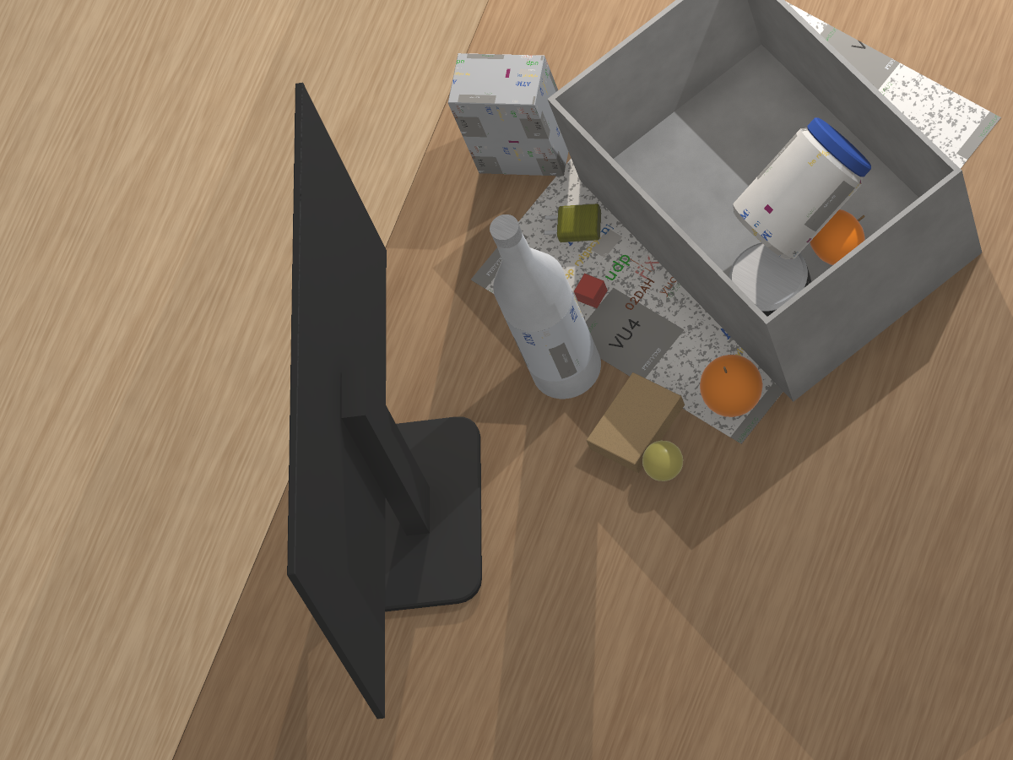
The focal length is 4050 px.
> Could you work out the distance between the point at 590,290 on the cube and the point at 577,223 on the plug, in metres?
0.09
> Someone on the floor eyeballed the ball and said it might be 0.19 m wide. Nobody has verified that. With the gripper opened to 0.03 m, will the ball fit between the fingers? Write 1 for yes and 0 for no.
0
